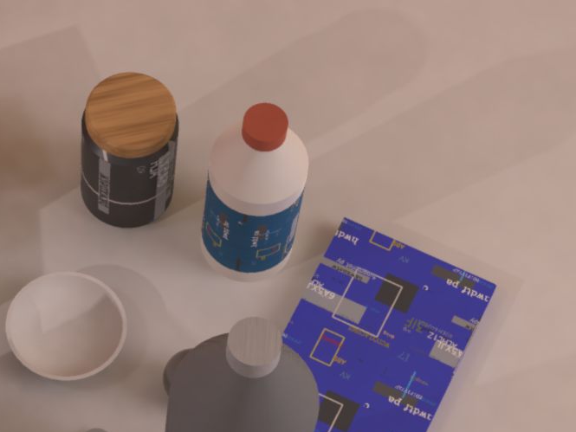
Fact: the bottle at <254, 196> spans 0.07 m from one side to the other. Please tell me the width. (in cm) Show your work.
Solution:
Actual size = 7.0 cm, as given
So the width is 7.0 cm.
